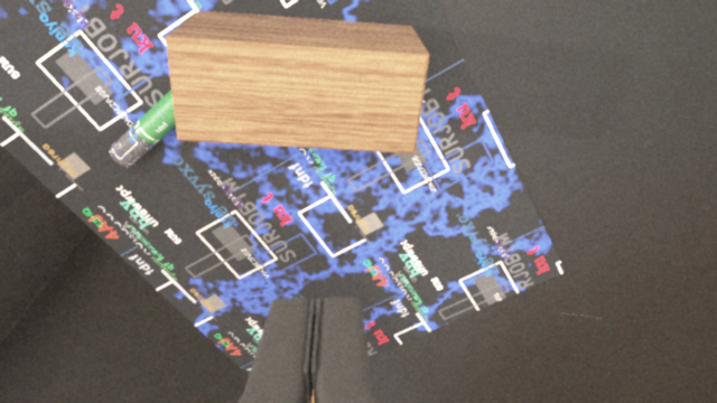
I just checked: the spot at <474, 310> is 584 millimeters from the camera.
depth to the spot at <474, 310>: 584 millimeters
